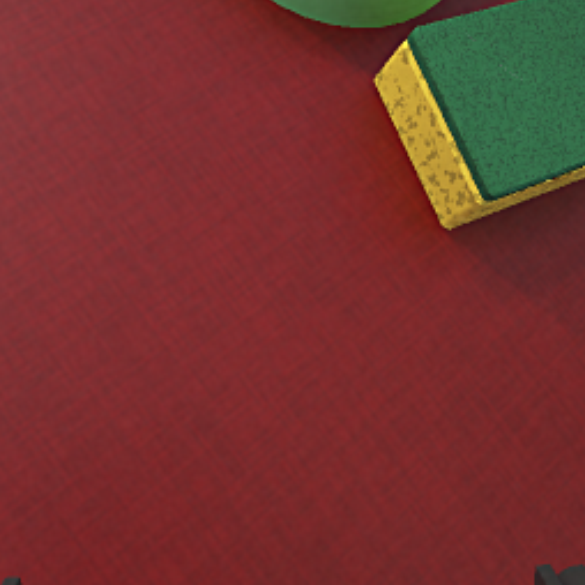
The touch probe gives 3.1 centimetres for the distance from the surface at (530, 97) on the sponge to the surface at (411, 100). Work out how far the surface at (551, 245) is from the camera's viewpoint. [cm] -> around 23.2 centimetres
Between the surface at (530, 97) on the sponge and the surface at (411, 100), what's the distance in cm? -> 3.1 centimetres
